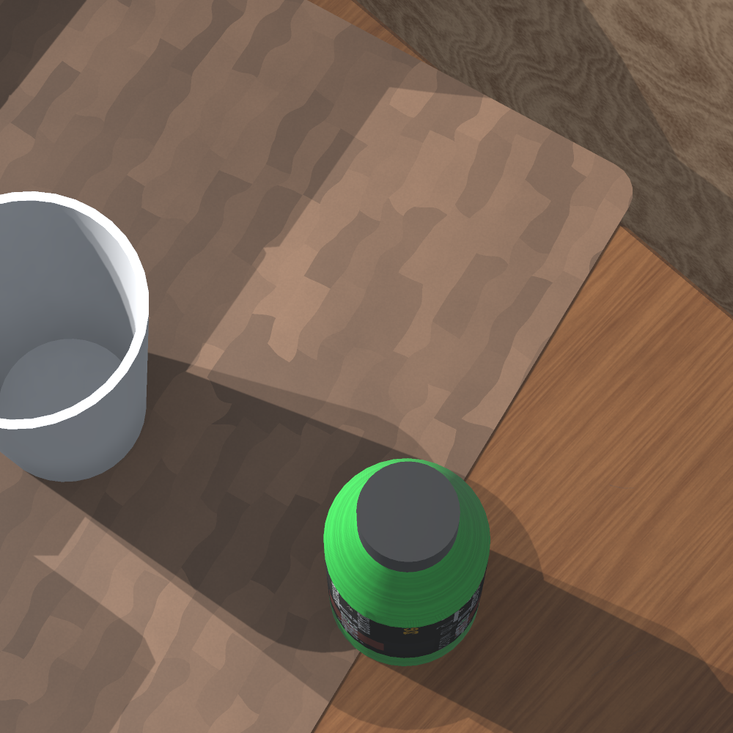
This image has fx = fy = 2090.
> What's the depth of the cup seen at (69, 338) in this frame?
approx. 72.8 cm
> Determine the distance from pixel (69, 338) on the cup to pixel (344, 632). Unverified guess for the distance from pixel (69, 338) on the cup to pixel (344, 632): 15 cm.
approx. 14.2 cm
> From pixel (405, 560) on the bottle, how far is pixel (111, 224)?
approx. 13.9 cm
